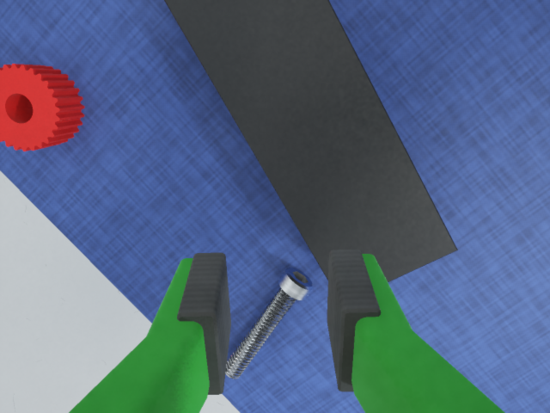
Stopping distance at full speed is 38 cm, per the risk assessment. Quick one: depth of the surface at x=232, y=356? Measured from the camera, the surface at x=232, y=356 is 23 cm away.
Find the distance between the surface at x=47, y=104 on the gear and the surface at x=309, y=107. The distance from the surface at x=47, y=104 on the gear to the surface at x=309, y=107 is 11 cm.
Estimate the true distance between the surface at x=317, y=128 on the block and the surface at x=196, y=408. From the surface at x=317, y=128 on the block to the surface at x=196, y=408 it is 11 cm.
